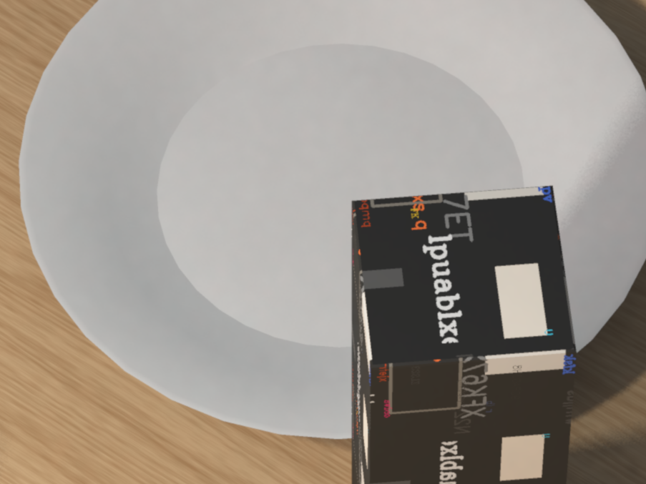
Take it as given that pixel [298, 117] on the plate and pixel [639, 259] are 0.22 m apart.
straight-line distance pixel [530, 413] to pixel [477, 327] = 0.06 m
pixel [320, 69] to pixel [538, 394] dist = 0.44 m
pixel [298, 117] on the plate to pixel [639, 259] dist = 0.22 m
